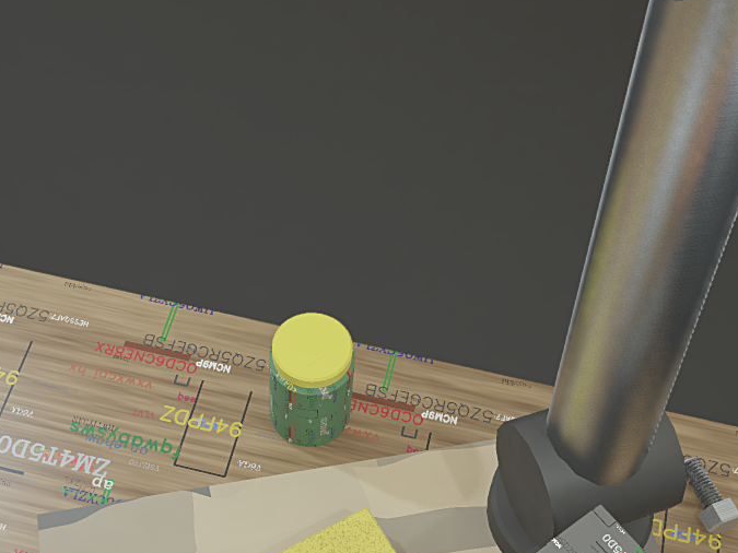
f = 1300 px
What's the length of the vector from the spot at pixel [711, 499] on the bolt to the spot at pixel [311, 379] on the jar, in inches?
14.6 in
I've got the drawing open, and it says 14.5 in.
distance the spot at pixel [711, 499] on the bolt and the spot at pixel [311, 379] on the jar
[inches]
14.5 in
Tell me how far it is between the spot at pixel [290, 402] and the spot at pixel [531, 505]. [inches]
8.7 in
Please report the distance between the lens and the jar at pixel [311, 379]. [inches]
42.5 in
